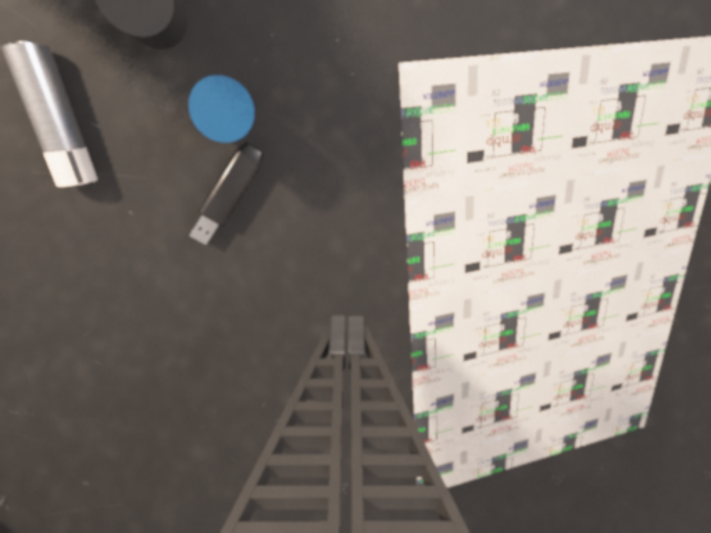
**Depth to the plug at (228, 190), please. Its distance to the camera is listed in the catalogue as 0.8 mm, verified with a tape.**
I think there's been a mix-up: it looks like 172 mm, not 0.8 mm.

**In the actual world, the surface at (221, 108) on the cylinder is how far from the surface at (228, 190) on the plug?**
49 mm

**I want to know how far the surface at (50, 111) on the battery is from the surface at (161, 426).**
168 mm

